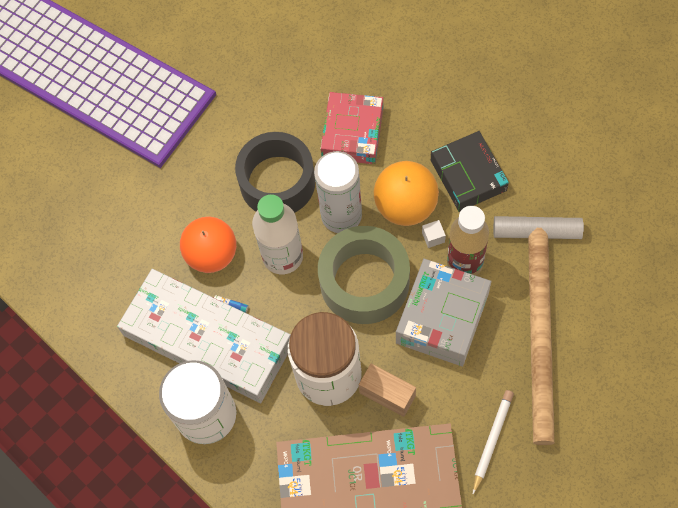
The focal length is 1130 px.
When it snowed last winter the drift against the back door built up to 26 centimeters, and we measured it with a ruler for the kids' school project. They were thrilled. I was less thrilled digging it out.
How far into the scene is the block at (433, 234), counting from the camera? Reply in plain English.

The depth is 143 centimeters.

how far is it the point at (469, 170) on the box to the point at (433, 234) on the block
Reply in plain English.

10 centimeters or so.

